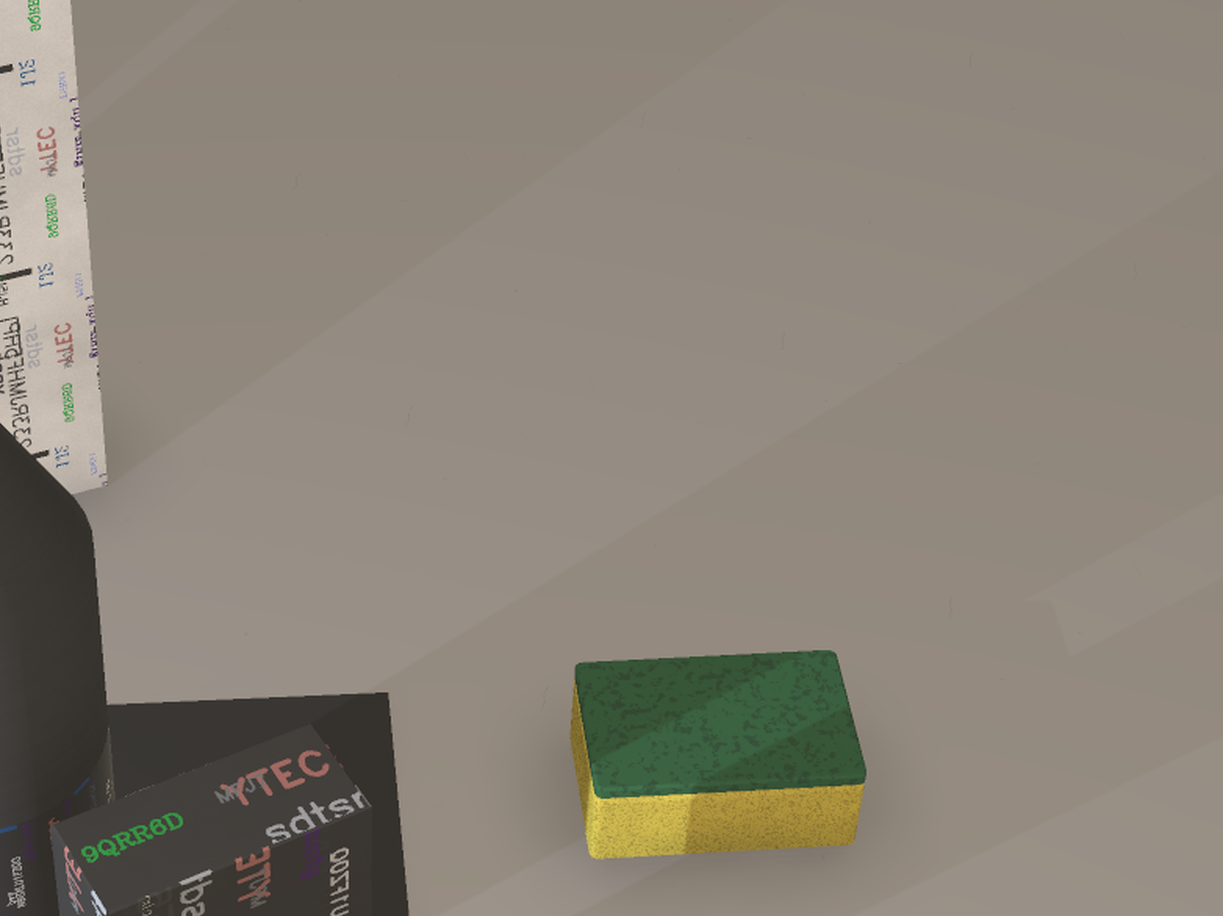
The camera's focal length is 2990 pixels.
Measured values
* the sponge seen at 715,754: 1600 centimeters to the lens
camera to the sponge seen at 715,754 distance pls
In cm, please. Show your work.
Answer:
1600 centimeters can't be right, so I'll go by the picture.
Real span ≈ 7.5 cm
Endpoints: (712, 656), (723, 851)
Span in pixels = √((723 - 712)² + (851 - 656)²) = 195 px
Distance = focal length · real span / span in pixels = 2990 · 7.5 / 195 = 115.0 cm
